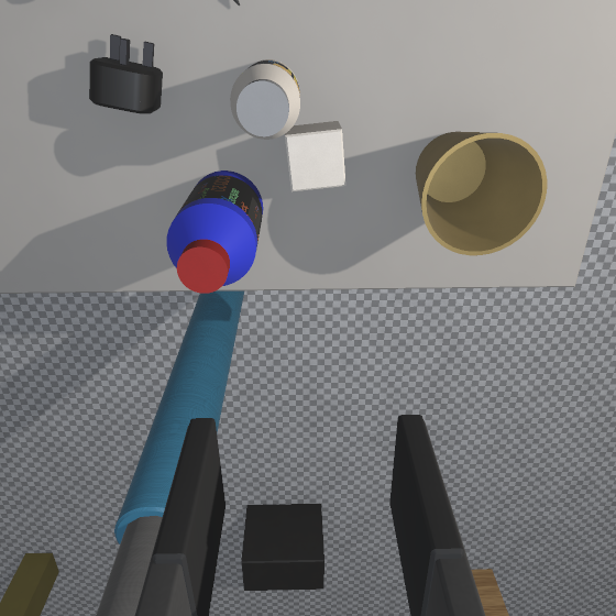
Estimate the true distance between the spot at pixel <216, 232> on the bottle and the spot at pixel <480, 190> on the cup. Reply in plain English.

21.7cm or so.

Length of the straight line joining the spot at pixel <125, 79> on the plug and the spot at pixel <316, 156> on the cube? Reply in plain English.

That's roughly 13.3cm.

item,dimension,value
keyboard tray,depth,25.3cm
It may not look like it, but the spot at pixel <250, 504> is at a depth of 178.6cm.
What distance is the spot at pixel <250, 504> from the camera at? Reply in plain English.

178.6cm, as you mentioned.

